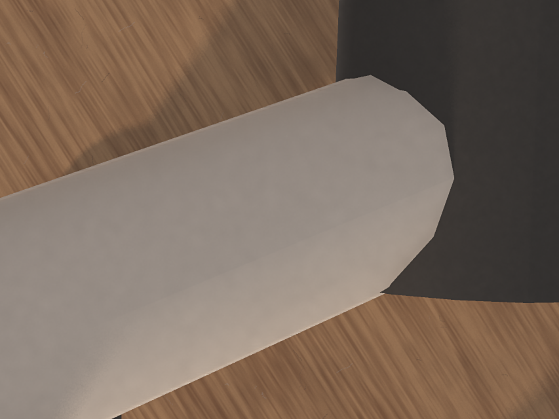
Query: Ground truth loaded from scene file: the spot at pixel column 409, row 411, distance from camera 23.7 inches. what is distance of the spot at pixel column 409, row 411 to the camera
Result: 23.7 inches
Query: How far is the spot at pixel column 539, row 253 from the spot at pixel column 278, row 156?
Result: 3.4 inches
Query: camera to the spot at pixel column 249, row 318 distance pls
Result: 9.8 inches
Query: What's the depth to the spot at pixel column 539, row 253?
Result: 10.6 inches
